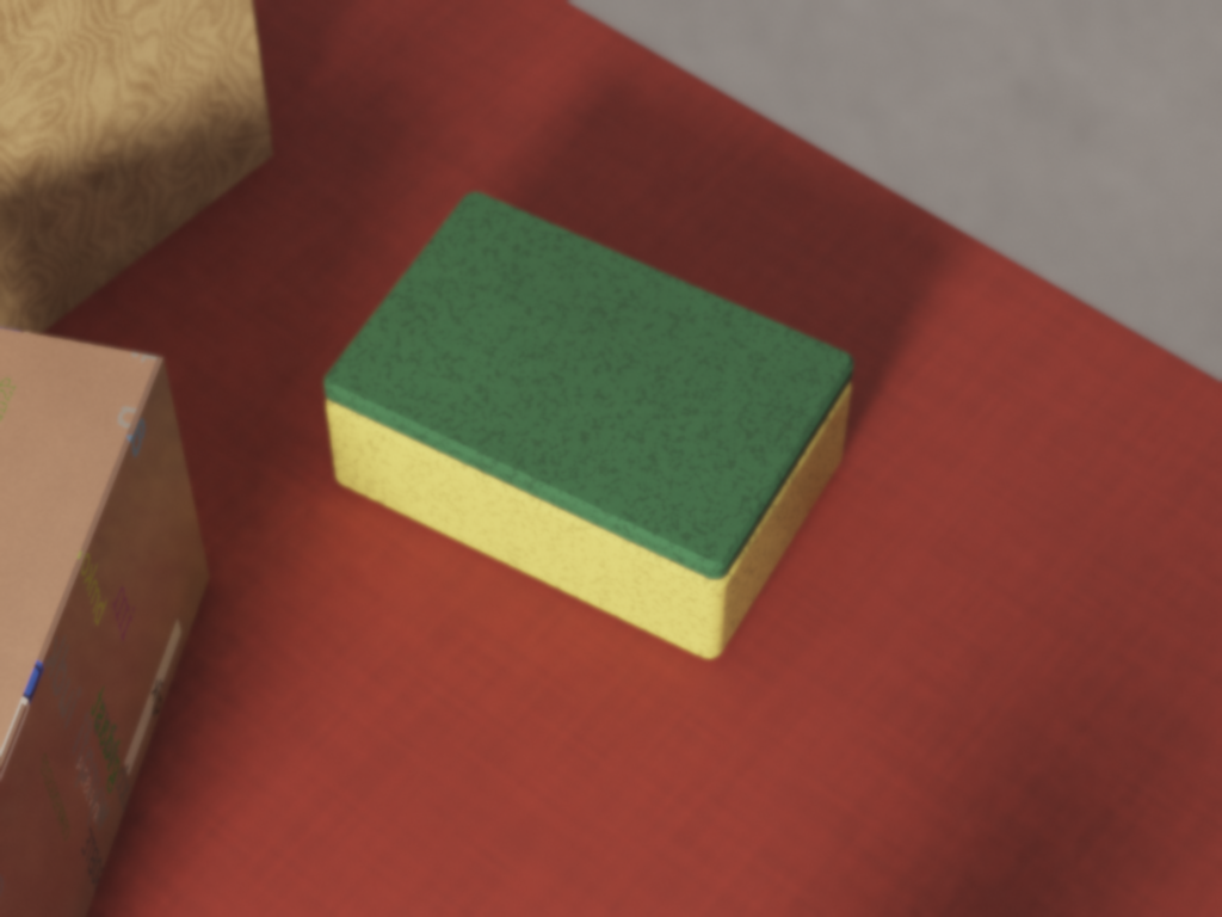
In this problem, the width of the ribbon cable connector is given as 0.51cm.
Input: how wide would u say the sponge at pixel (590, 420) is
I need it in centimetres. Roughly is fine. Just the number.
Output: 6
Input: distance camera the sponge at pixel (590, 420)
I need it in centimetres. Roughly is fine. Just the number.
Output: 52
